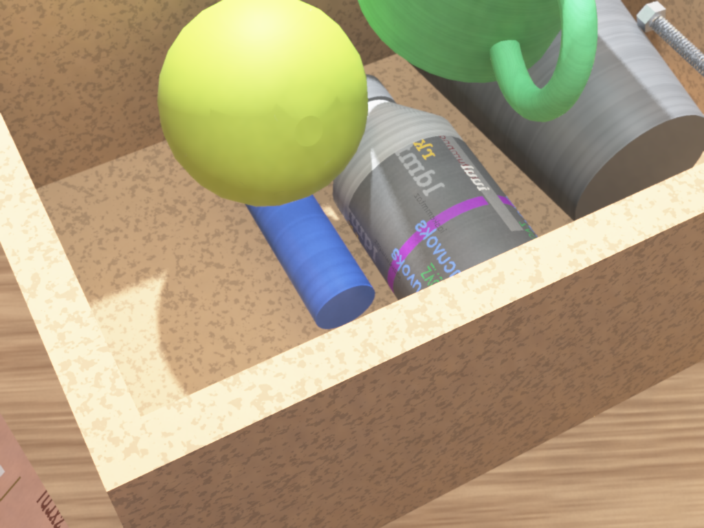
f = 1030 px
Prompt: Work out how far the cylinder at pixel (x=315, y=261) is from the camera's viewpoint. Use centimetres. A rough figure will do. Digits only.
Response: 37

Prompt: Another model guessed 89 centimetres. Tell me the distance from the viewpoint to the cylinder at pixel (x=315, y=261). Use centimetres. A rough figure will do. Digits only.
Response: 37

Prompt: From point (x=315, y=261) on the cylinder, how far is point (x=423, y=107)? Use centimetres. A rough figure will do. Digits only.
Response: 11

